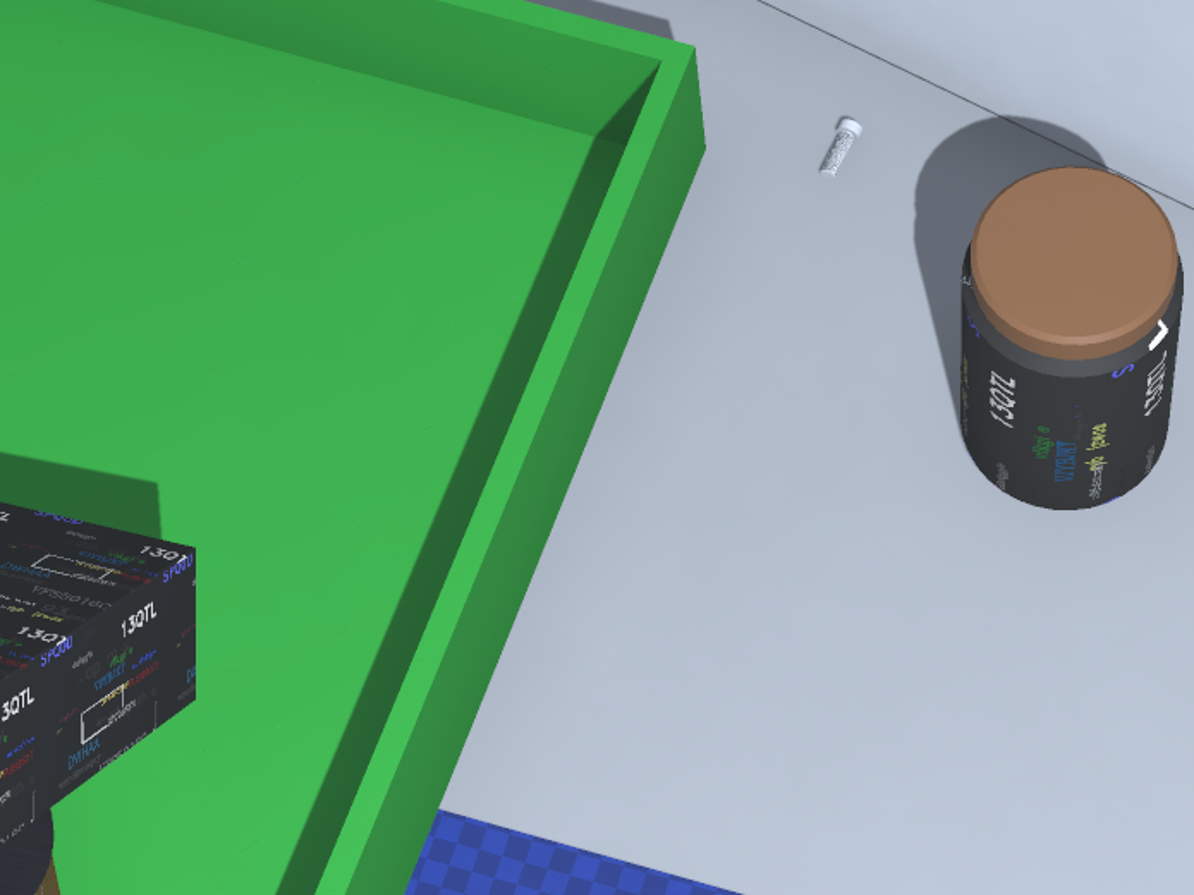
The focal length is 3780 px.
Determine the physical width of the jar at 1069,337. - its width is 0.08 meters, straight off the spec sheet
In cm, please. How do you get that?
Actual span = 8.0 cm, as given
Answer: 8.0 cm
